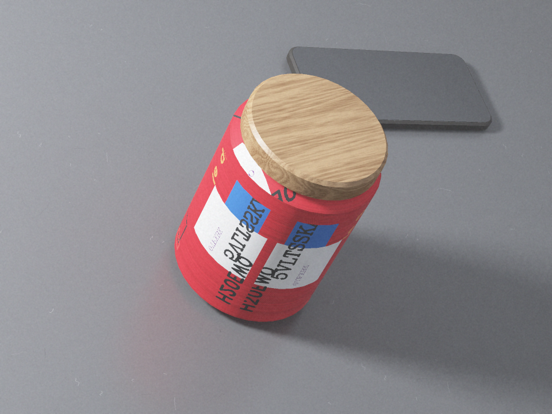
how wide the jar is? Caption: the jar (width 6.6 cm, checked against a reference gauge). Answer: 6.6 cm wide.
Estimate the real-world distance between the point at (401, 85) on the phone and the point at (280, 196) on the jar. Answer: I get 21.2 cm.
